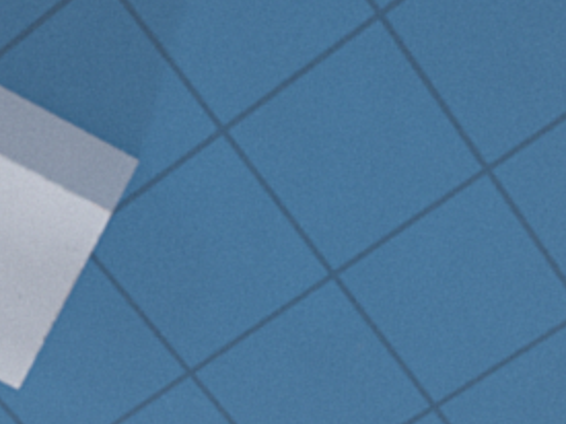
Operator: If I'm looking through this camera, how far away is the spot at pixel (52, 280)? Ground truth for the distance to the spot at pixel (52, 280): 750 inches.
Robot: It looks closer to 6.2 inches, so I'd double-check that 750 inches.
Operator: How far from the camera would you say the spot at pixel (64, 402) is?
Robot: 7.8 inches
